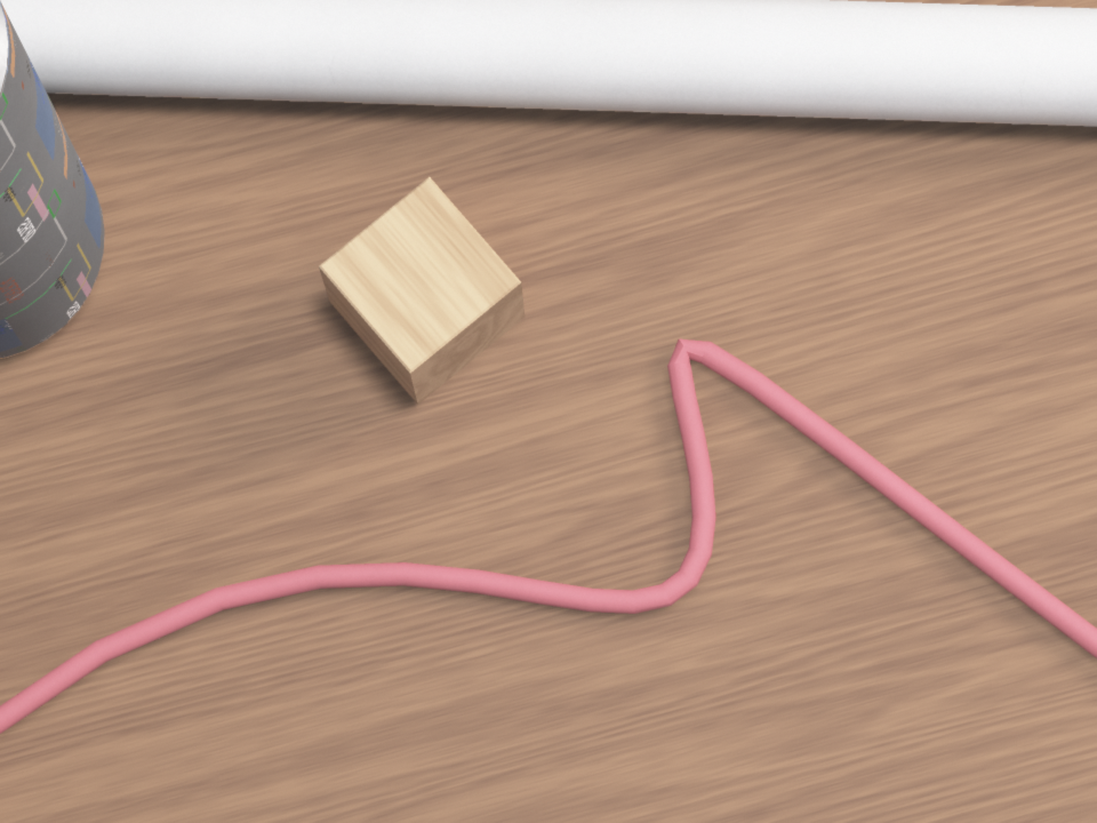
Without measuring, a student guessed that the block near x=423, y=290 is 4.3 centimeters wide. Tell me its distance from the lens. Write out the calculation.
True size ≈ 3.4 cm
Opposite edges: (363, 340), (483, 240)
Size in pixels = √((483 − 363)² + (340 − 240)²) = 156 px
Focal length ≈ 3680 px
Distance from the camera = focal length × true size / size in pixels = 3680 × 3.4 / 156 = 80.2 cm
